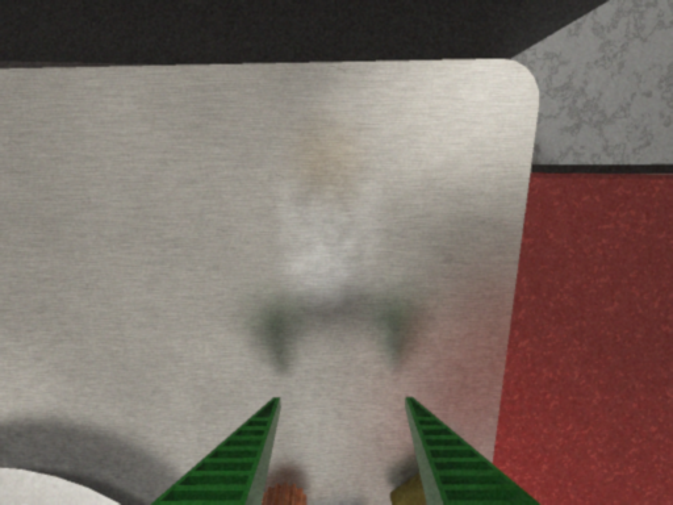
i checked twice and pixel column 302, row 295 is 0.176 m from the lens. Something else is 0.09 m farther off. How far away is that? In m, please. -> 0.266
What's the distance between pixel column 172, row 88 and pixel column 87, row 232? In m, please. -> 0.085
